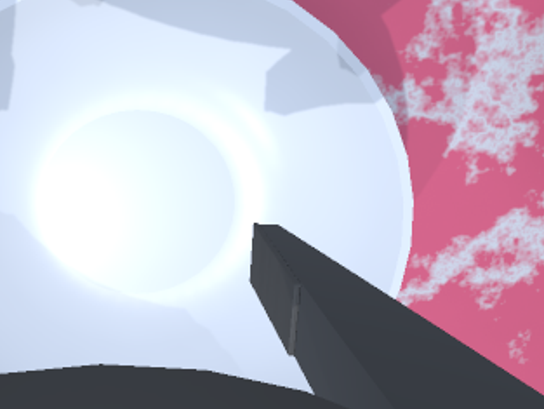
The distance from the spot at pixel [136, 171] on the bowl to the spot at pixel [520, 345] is 176 mm.
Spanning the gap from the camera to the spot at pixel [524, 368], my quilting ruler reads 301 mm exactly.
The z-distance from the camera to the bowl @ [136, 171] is 231 mm.
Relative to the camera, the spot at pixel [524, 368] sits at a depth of 301 mm.
